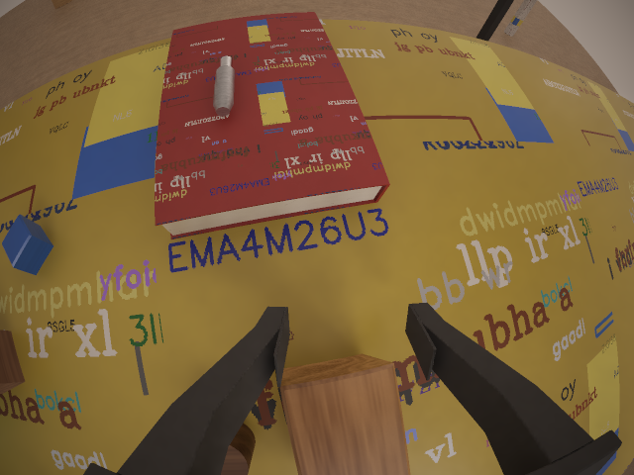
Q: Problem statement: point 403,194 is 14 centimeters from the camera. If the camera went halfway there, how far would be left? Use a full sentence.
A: That would be 7 centimeters.
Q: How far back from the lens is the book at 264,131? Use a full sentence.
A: The distance between the lens and the book at 264,131 is 12 centimeters.
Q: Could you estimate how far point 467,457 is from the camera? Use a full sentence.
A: The depth at point 467,457 is 10.1 centimeters.
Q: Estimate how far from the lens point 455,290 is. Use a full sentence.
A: The camera is separated from point 455,290 by 12.7 centimeters.
